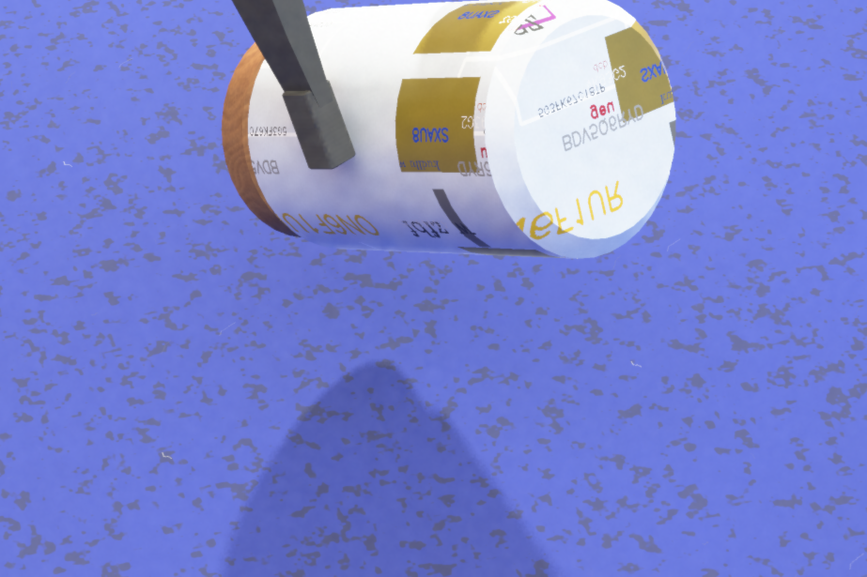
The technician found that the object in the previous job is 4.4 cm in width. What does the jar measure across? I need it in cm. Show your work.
Depth ≈ 93.6 cm
Endpoints: (448, 3), (448, 252)
Apparent size = 252 − 3 = 249 px
Focal length ≈ 3060 px
Actual size = depth × apparent size ÷ focal length = 93.6 × 249 ÷ 3060 = 7.6 cm
